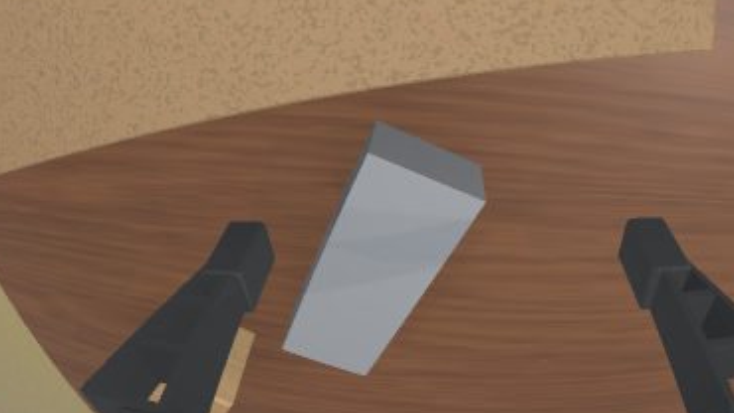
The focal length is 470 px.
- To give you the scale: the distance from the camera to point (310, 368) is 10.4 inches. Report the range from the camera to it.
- 10.4 inches
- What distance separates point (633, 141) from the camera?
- About 6.1 inches
